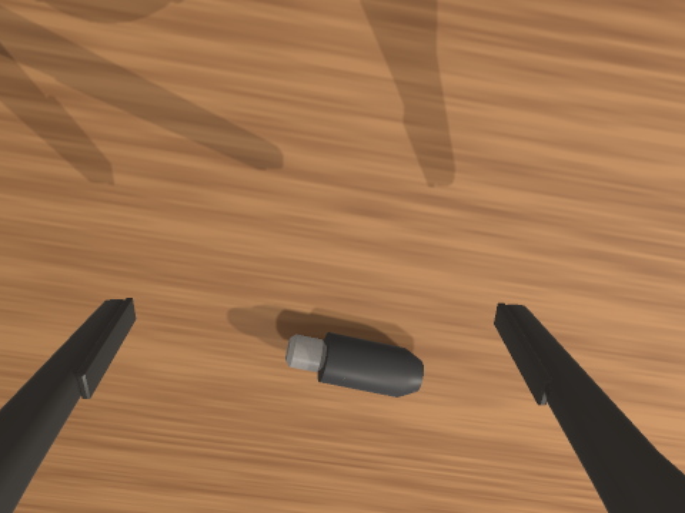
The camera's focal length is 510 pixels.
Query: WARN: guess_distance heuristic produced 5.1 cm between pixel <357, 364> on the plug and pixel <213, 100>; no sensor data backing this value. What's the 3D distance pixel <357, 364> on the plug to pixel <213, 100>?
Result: 10.4 cm
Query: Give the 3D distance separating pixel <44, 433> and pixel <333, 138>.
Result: 11.6 cm
